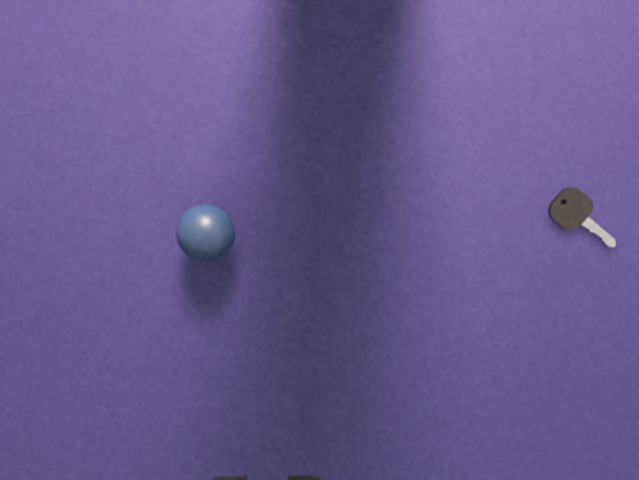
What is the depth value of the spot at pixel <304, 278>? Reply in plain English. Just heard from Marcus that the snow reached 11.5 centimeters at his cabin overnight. Depth: 29 centimeters.
